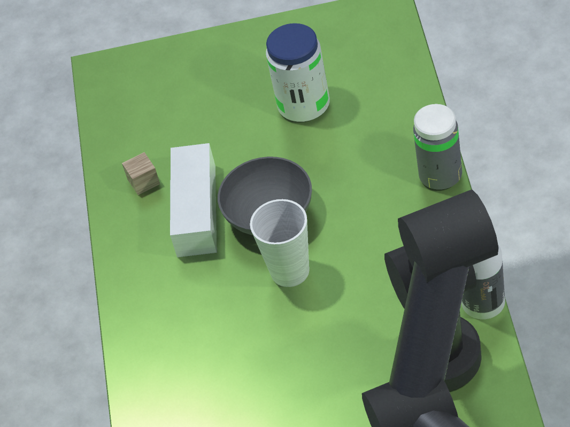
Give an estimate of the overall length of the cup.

12 centimetres

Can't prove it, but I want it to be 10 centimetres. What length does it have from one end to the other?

12 centimetres

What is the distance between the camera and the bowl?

238 centimetres

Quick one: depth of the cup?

228 centimetres

